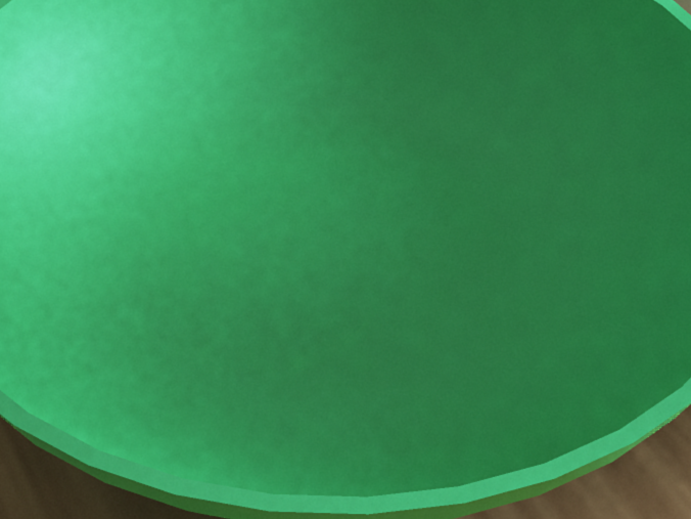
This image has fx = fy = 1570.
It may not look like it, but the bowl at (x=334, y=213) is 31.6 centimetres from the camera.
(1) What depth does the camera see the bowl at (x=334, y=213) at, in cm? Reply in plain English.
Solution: That's 31.6 centimetres.
